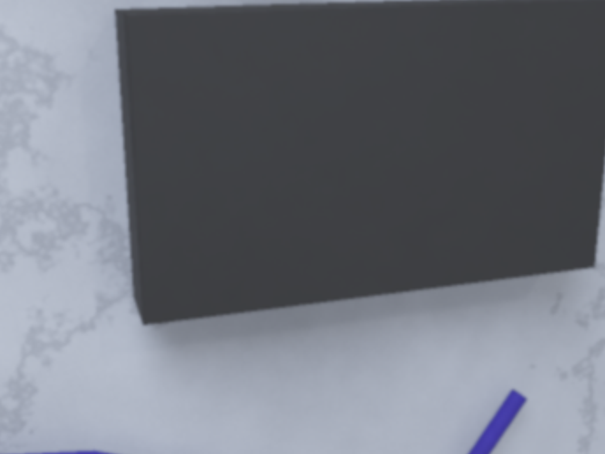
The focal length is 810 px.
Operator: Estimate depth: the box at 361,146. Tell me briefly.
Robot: The range from the camera to the box at 361,146 is 19.6 centimetres.
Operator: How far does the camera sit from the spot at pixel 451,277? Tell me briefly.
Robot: The depth of the spot at pixel 451,277 is 21.4 centimetres.
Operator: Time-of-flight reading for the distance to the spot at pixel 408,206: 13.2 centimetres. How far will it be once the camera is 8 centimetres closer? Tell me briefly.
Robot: Going by the figure you gave, it's 5.2 centimetres.
